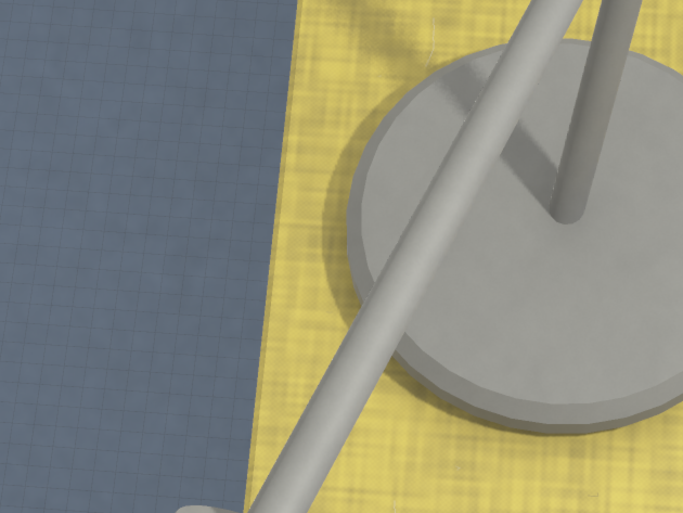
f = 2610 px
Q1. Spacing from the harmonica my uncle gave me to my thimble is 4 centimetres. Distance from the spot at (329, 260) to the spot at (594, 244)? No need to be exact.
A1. 9 centimetres

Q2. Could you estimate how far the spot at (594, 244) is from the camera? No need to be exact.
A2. 85 centimetres

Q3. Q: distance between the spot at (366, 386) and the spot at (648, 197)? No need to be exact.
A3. 28 centimetres

